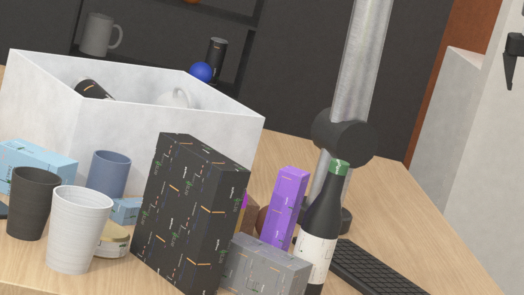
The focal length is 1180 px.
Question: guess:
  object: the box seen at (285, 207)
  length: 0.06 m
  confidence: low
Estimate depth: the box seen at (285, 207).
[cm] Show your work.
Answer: True span ≈ 12.7 cm
Edge pixels: (273, 245), (296, 167)
Apparent span = √((296 − 273)² + (245 − 167)²) = 81 px
Distance = focal length × true span ÷ apparent span = 1180 × 12.7 ÷ 81 = 185.0 cm
